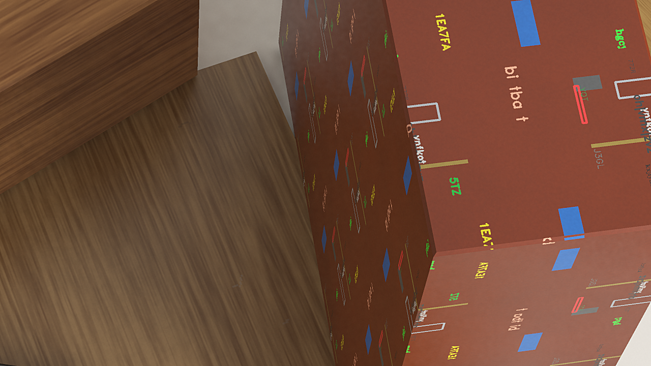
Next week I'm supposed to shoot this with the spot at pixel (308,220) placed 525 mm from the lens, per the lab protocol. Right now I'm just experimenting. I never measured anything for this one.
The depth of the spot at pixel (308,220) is 714 mm.
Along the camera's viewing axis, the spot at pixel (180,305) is 698 mm out.
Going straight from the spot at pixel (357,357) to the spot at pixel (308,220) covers 88 mm.
